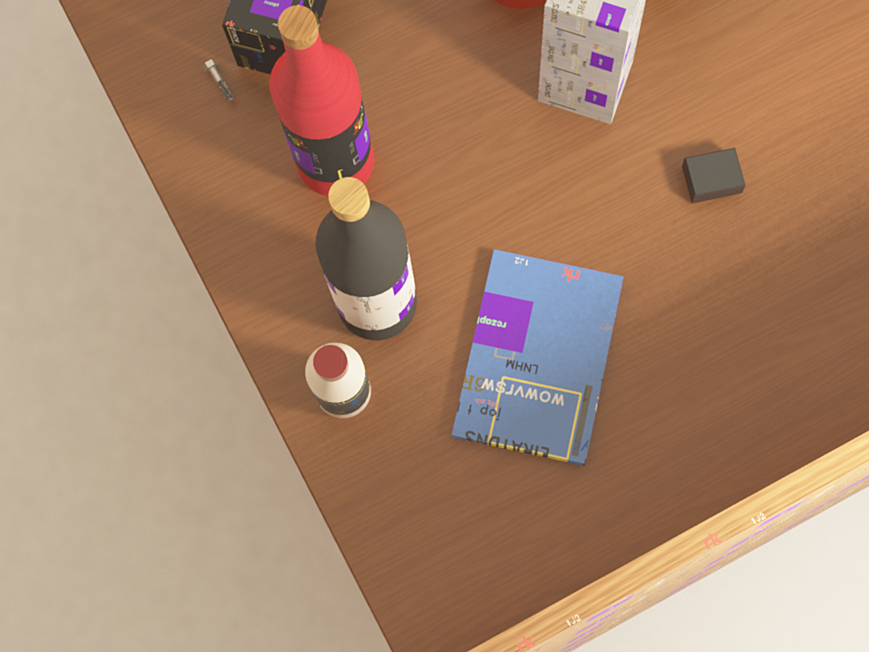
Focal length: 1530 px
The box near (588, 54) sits 1.37 meters from the camera.
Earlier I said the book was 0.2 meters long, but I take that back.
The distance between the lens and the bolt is 1.51 meters.
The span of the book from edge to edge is 0.13 meters.
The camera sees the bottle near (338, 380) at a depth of 1.33 meters.
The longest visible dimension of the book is 0.18 meters.
